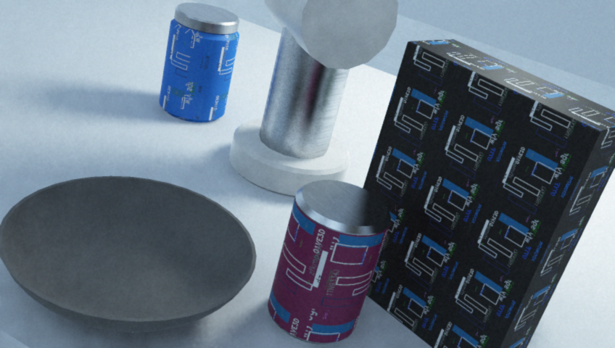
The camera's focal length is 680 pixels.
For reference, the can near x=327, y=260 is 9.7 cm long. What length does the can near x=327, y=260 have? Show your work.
Actual size ≈ 9.7 cm (from the question)
There's nothing to calculate: the length is 9.7 cm.
